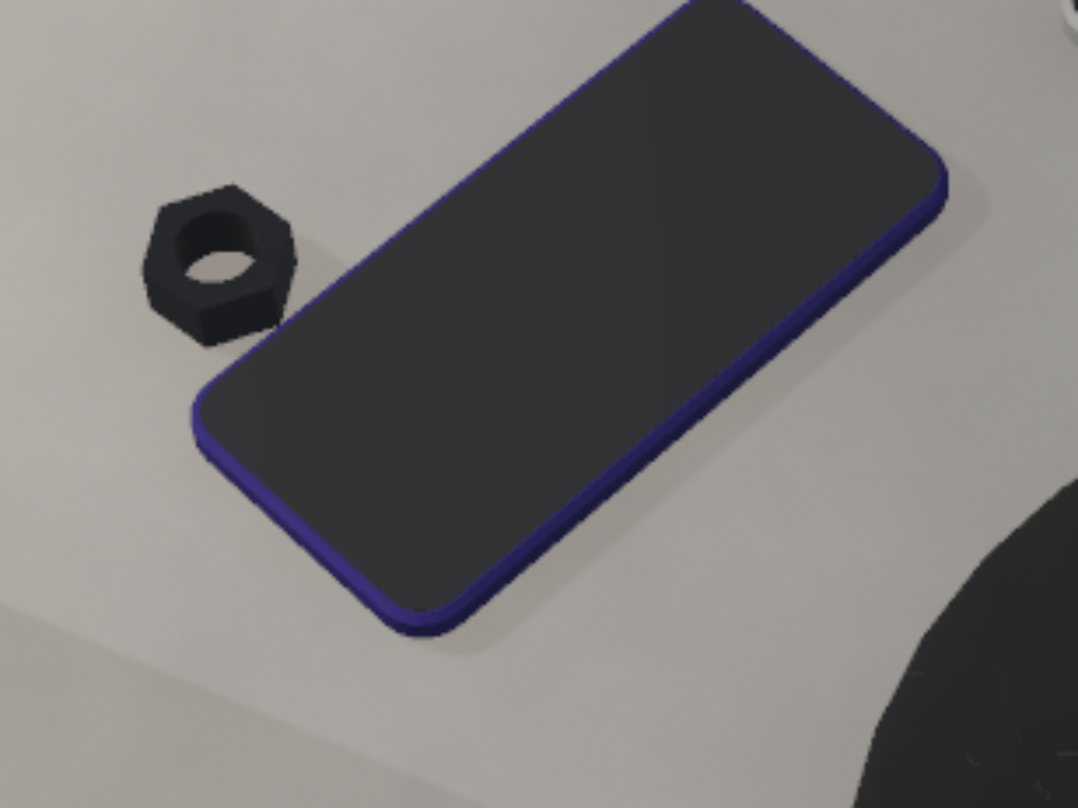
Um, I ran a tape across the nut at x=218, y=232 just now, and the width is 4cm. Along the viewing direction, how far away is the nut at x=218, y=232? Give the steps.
Actual span ~ 4.0 cm, as given
Endpoints: (149, 288), (292, 243)
Span in the image = sqrt((292 - 149)**2 + (288 - 243)**2) = 150 px
Focal length ~ 4100 px
Depth = focal length * actual span / span in the image = 4100 * 4.0 / 150 = 109.3 cm
